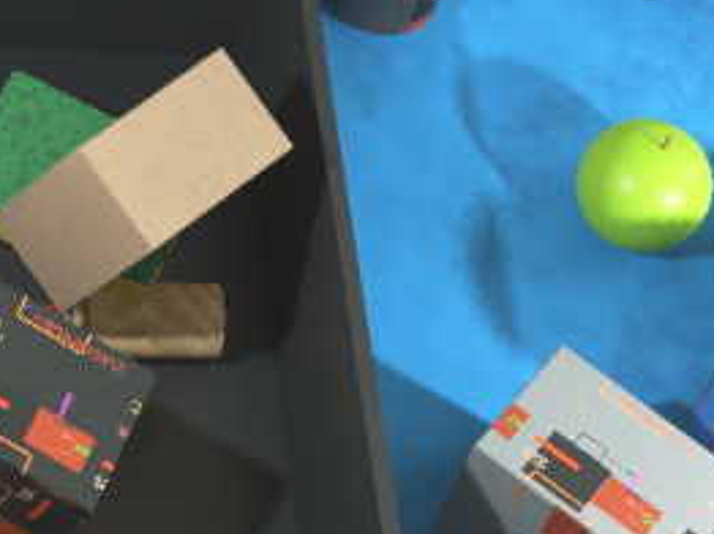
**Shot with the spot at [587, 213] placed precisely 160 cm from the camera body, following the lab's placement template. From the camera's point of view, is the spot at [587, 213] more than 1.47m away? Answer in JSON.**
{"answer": true}

